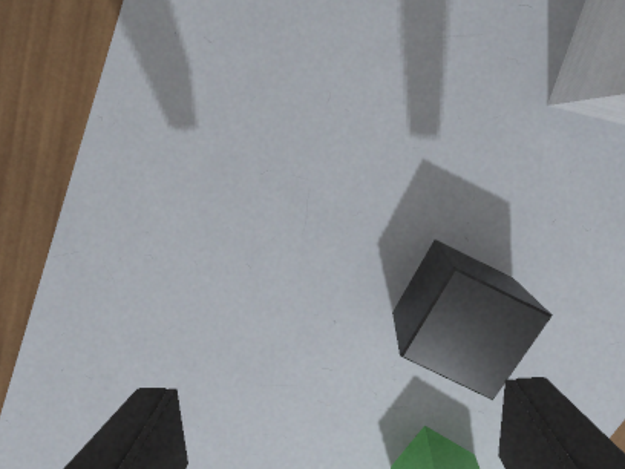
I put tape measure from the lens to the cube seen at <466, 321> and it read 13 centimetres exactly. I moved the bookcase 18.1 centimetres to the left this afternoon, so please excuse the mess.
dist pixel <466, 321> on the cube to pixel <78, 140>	16.7 centimetres.
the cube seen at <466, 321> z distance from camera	13 centimetres.
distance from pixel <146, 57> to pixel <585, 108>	16.1 centimetres.
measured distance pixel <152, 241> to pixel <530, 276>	16.1 centimetres.
